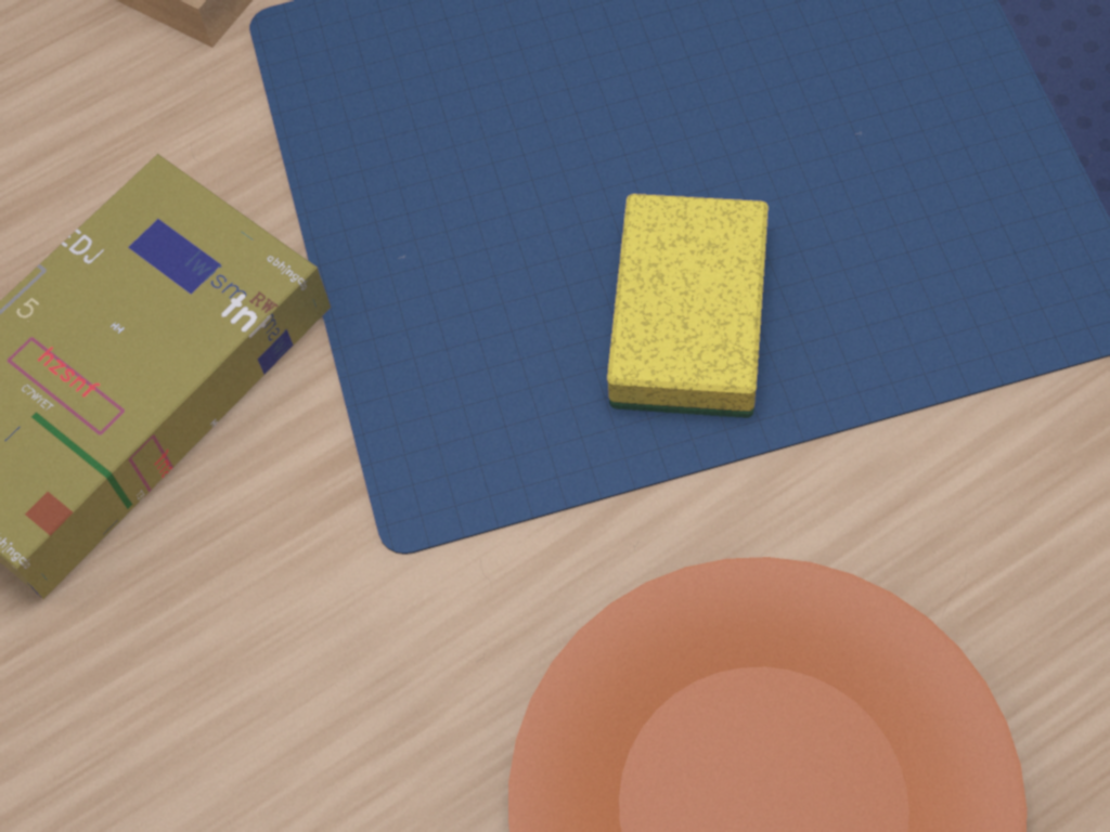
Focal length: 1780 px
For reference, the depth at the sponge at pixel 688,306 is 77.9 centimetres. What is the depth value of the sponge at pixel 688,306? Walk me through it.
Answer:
Distance from the camera: about 77.9 cm (your figure)
No estimate is needed, so the answer is 77.9 cm.
